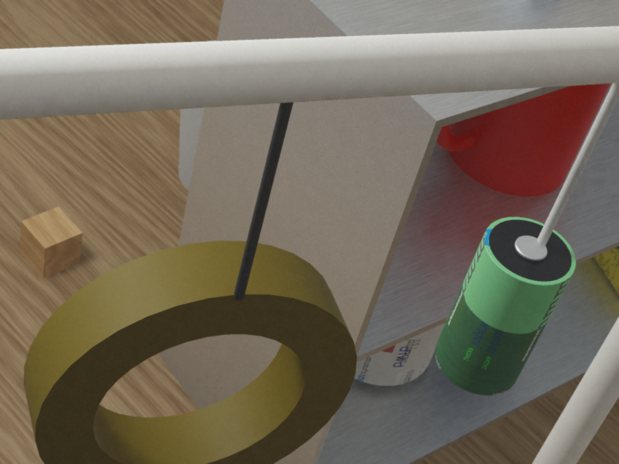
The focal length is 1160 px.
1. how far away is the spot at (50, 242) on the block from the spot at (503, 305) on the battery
around 48.6 cm
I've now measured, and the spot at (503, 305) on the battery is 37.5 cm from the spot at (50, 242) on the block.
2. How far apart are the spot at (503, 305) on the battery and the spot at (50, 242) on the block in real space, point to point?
37.5 cm
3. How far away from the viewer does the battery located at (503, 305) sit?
around 30.7 cm
